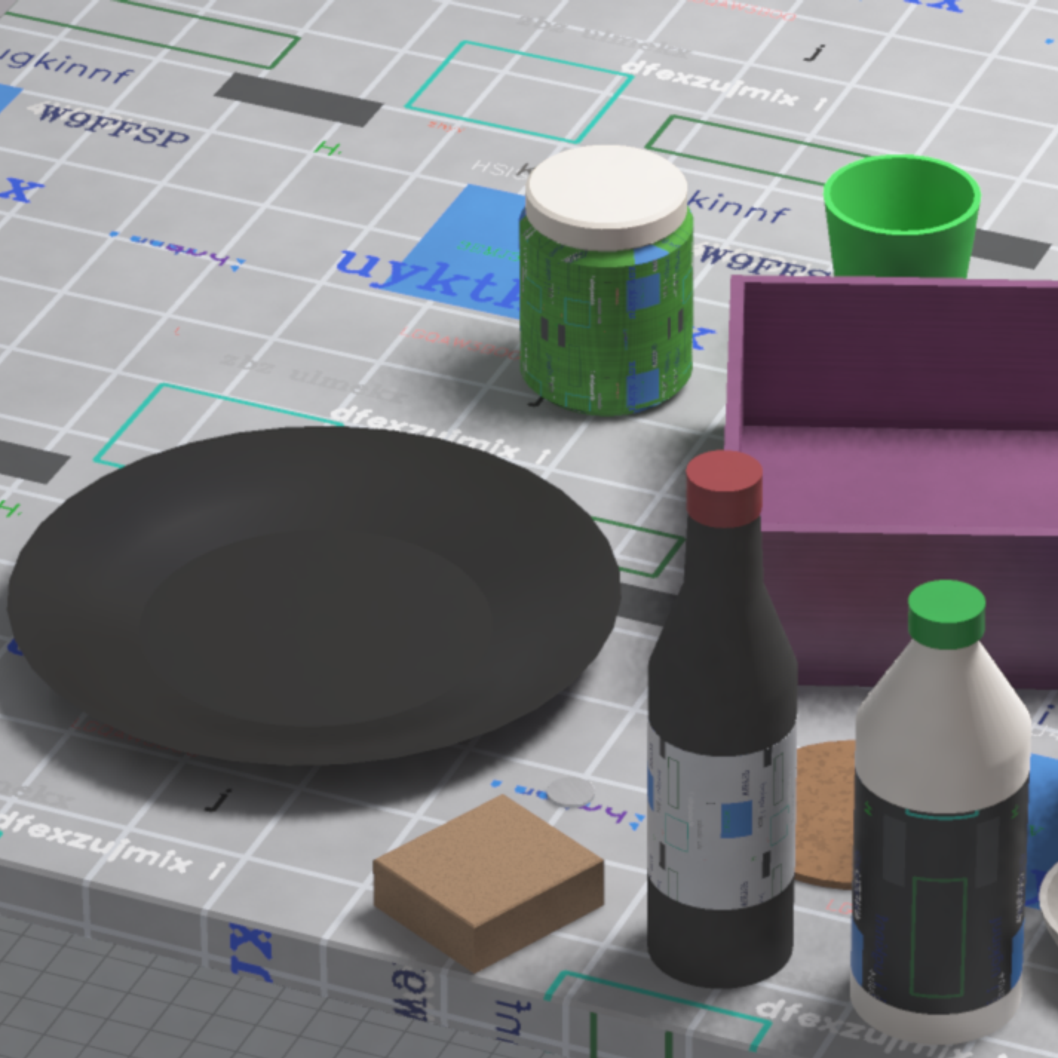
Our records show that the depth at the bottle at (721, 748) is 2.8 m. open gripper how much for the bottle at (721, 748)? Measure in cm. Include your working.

Distance from the camera = 280.0 cm (given)
Endpoints: (647, 719), (796, 719)
Apparent size = 796 - 647 = 149 px
Focal length ~ 7410 px
Real size = distance from the camera * apparent size / focal length = 280.0 * 149 / 7410 = 5.6 cm
